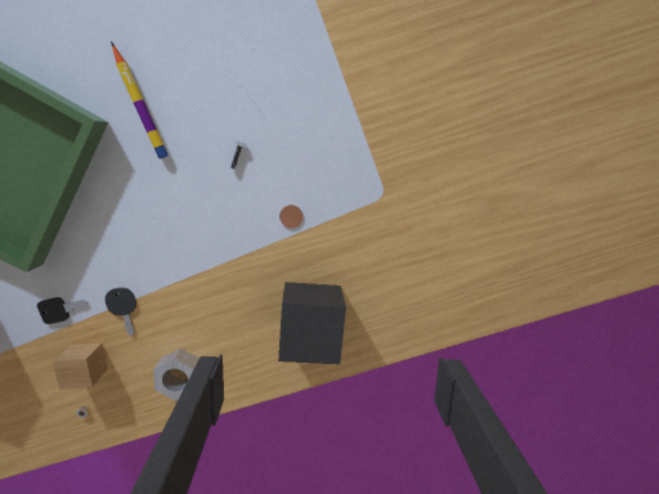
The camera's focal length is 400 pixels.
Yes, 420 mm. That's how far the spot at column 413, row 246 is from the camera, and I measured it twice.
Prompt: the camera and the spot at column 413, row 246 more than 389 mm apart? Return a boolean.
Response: True

